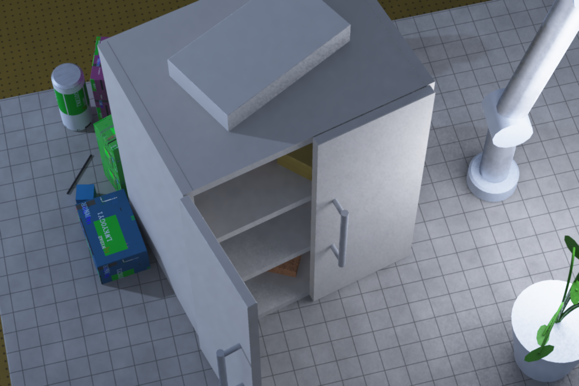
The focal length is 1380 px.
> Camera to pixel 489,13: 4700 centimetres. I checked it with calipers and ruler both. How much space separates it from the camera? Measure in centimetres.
Roughly 249 centimetres. The 4700 centimetres figure must have the wrong number or unit.
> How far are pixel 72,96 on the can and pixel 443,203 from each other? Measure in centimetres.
64 centimetres.
